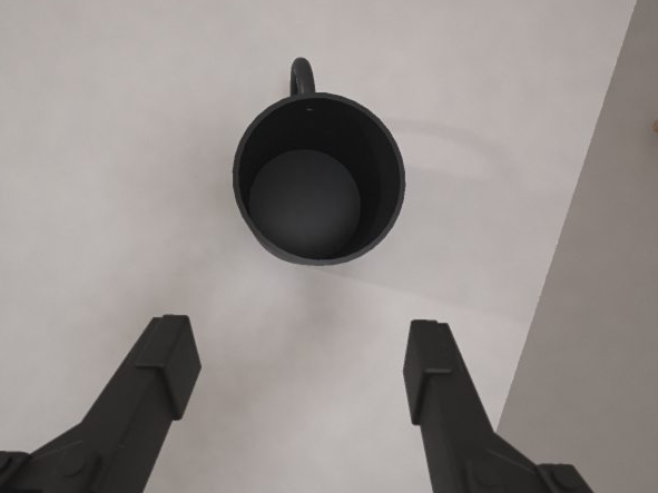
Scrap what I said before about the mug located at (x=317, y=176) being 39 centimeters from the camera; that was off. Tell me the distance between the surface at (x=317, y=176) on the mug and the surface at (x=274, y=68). 9 centimeters
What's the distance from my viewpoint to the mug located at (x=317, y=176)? 29.6 centimeters
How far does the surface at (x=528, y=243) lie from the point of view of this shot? 32.5 centimeters
